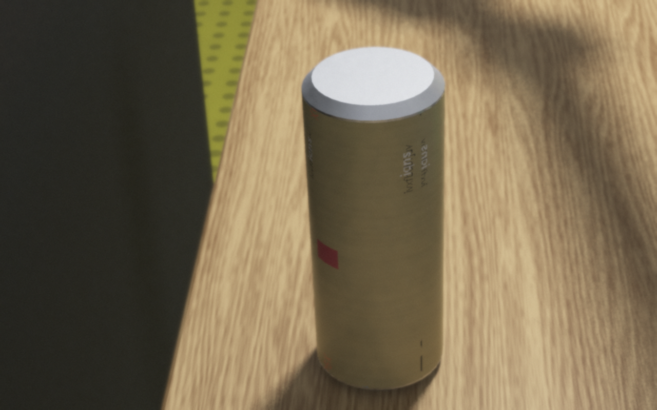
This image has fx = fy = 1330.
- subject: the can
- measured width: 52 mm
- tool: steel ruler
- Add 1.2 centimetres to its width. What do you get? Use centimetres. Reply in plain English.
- Going by the figure you gave, it's 6.4 centimetres.
